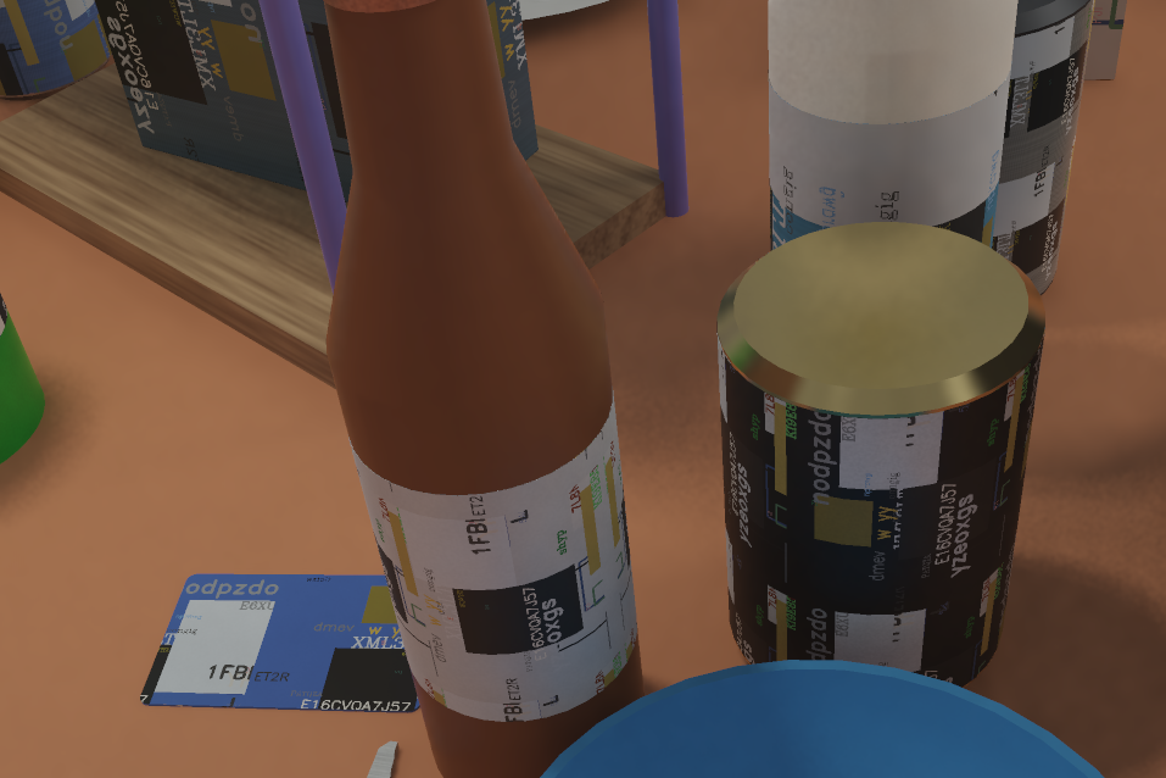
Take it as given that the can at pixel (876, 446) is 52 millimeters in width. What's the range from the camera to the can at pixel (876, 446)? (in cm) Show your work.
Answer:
Real size = 5.2 cm, as given
Opposite edges: (721, 431), (1024, 464)
Apparent size = √((1024 − 721)² + (464 − 431)²) = 305 px
Focal length ≈ 1500 px
Depth = focal length × real size ÷ apparent size = 1500 × 5.2 ÷ 305 = 25.6 cm
